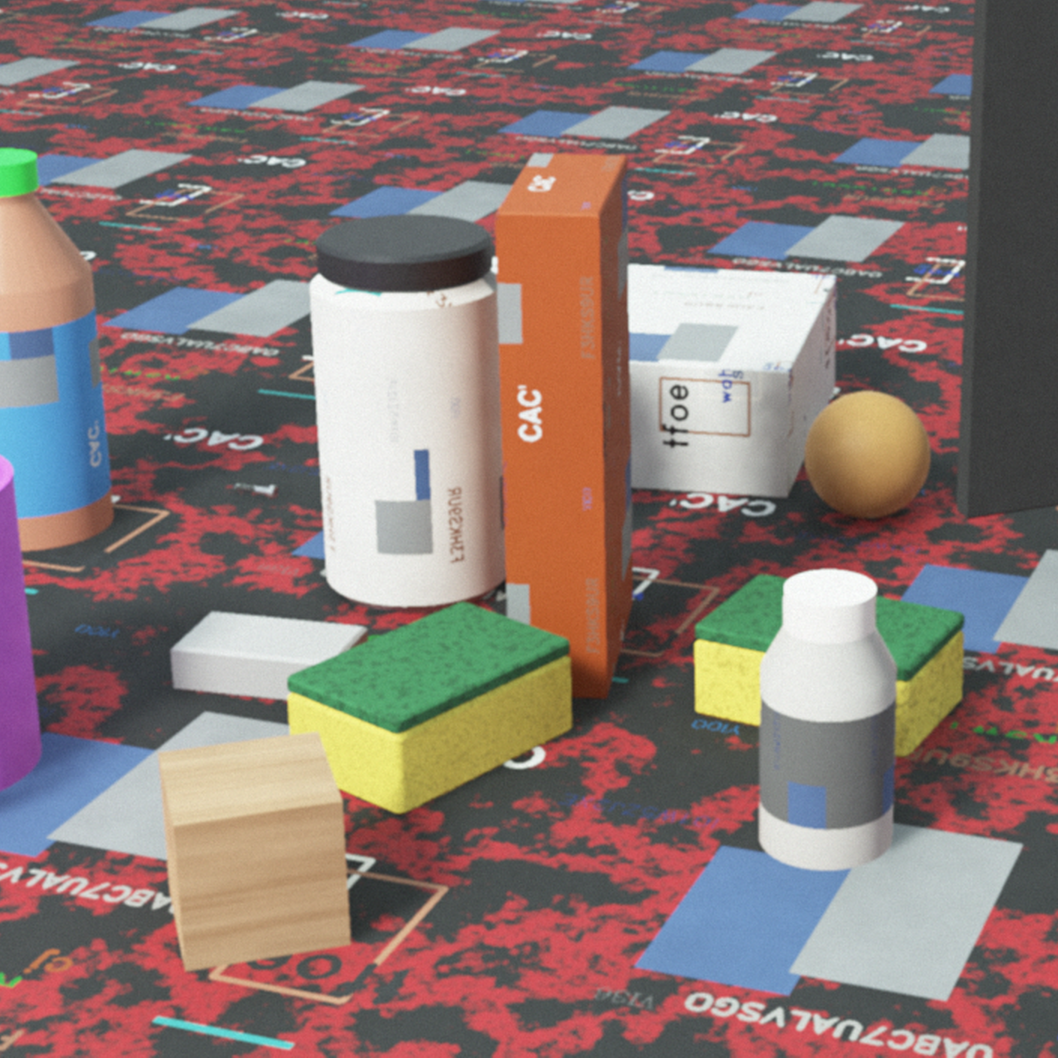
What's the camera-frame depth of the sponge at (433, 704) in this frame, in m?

0.847

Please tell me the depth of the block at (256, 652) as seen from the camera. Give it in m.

0.927

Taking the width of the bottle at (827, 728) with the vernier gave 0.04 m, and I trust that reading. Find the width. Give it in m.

0.04

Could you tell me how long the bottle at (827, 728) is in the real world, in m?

0.09

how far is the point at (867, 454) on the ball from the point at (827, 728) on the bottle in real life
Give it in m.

0.273

